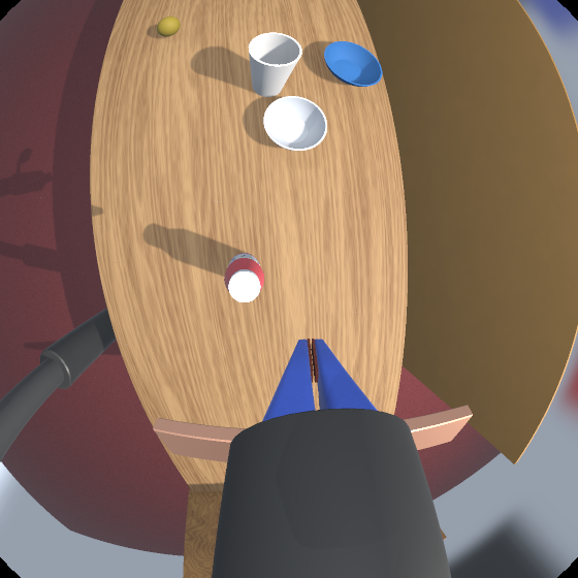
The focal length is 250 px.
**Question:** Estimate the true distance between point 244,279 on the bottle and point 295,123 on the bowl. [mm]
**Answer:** 265

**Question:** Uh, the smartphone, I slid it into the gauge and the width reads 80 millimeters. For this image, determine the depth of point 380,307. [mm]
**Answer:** 413

